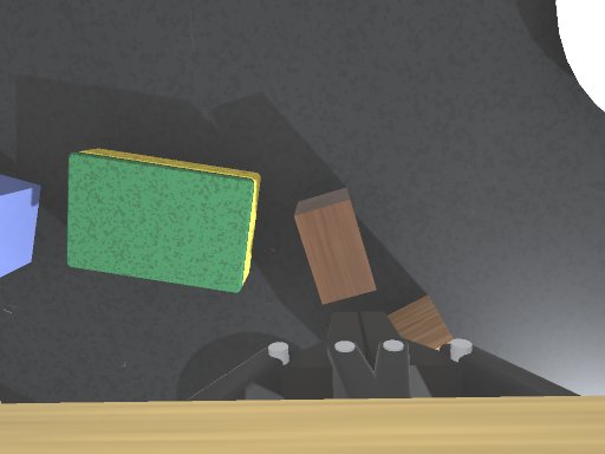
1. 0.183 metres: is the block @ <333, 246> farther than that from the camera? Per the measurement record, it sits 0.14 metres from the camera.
no
